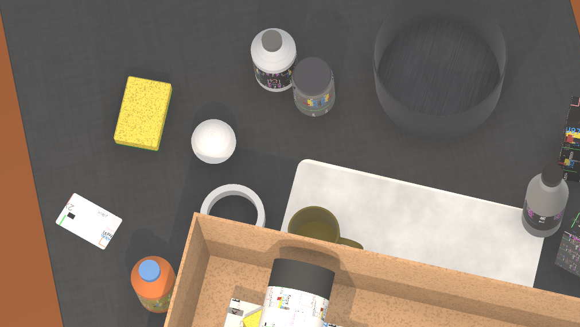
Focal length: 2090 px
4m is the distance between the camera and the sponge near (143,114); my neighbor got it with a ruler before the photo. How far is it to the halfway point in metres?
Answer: 2m
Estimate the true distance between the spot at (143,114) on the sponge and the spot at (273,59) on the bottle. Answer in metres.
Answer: 0.28m
